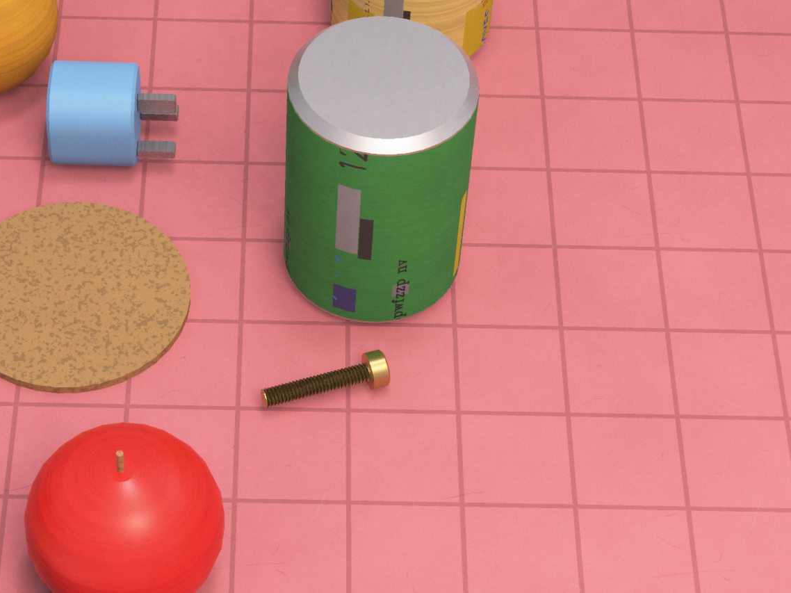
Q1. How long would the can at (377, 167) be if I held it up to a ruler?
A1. ~126 mm

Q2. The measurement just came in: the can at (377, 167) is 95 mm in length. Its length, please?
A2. 95 mm

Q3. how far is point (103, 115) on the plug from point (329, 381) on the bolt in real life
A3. ~116 mm

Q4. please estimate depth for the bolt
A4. ~672 mm

